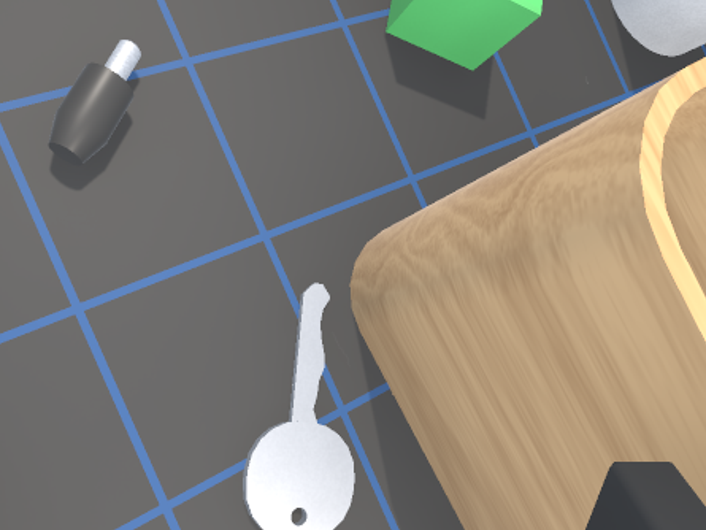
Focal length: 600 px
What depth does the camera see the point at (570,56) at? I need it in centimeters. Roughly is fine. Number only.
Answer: 21
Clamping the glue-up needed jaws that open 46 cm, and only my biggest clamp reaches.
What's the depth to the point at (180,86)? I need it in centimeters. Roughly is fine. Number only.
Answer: 15
